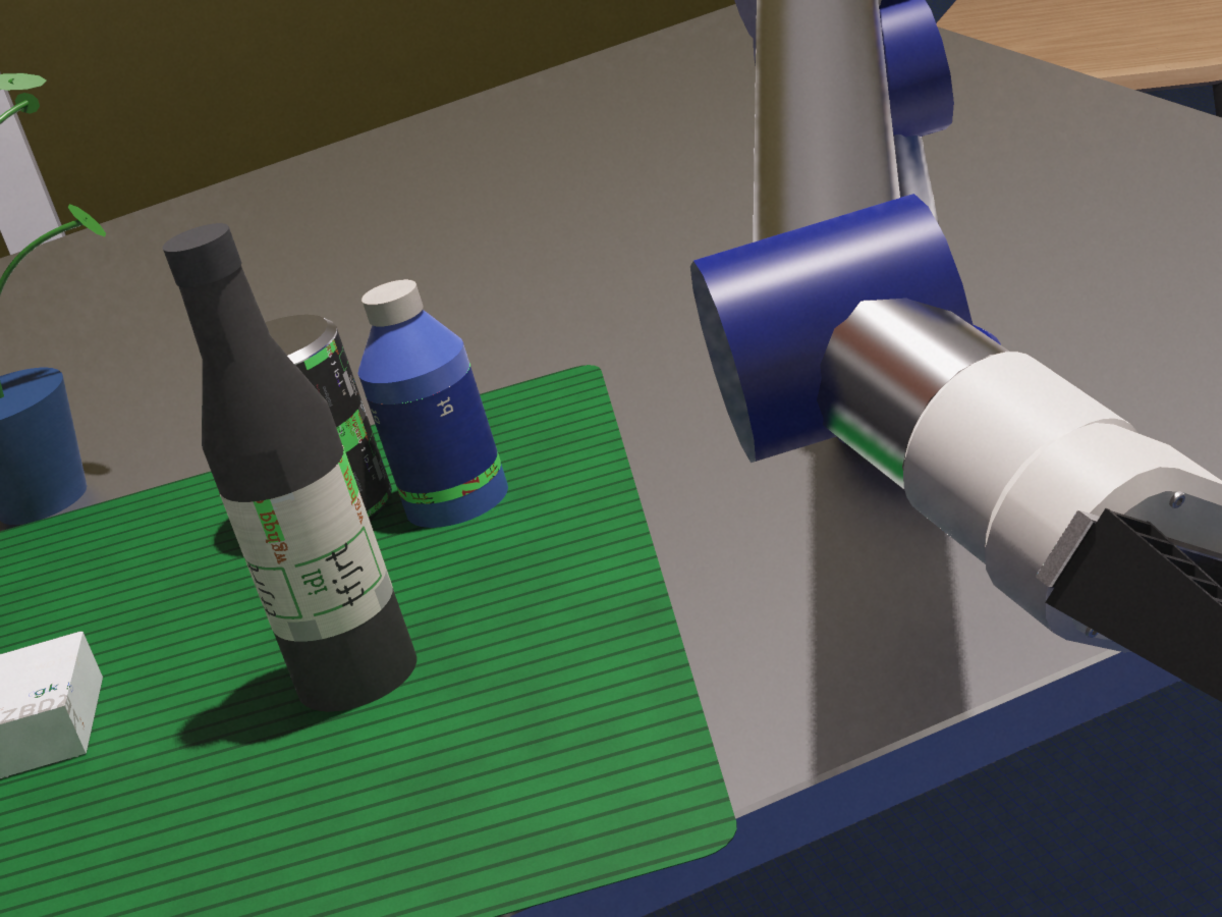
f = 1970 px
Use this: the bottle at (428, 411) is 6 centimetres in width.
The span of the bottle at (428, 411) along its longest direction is 14.2 centimetres.
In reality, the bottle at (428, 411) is 6 centimetres wide.
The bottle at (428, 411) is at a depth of 109.9 centimetres.
